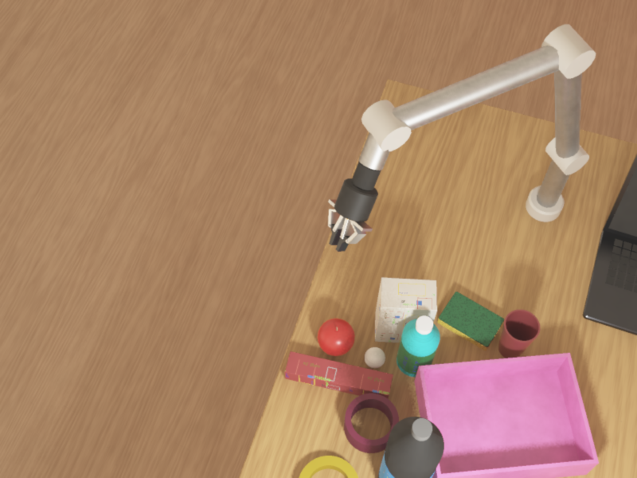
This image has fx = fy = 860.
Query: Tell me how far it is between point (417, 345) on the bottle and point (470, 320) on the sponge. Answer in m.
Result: 0.19 m.
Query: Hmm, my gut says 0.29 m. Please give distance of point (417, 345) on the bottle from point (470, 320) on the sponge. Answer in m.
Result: 0.19 m.
